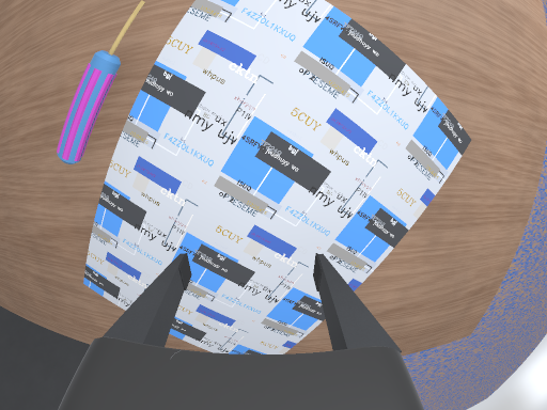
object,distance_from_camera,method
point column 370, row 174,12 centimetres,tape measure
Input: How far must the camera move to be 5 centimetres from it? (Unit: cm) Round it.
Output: 7 centimetres
